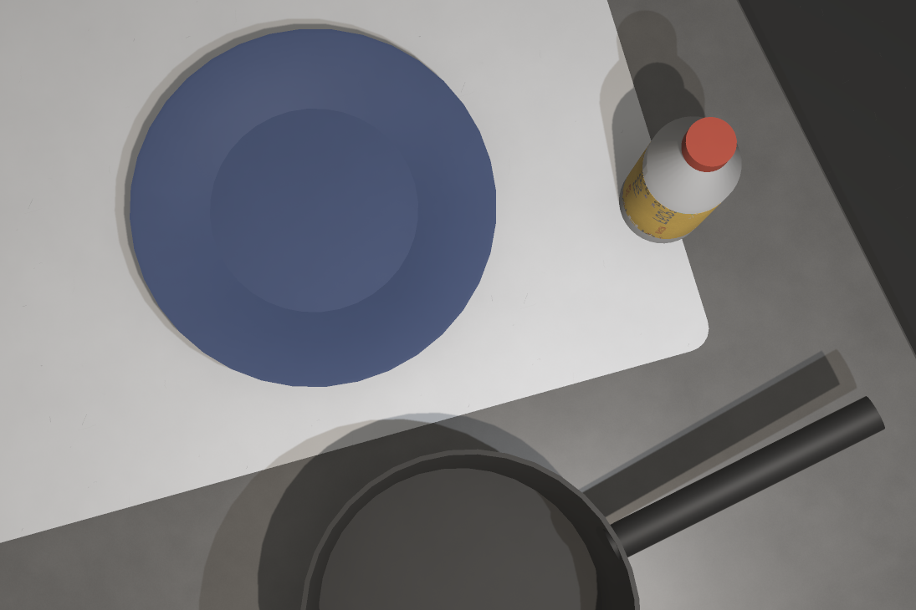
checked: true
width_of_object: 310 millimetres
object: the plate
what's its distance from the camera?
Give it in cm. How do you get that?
Real size ~ 31.0 cm (your figure)
Opposite edges: (130, 208), (495, 208)
Size in pixels = 495 - 130 = 365 px
Focal length ~ 1440 px
Depth = focal length * real size / size in pixels = 1440 * 31.0 / 365 = 122.3 cm
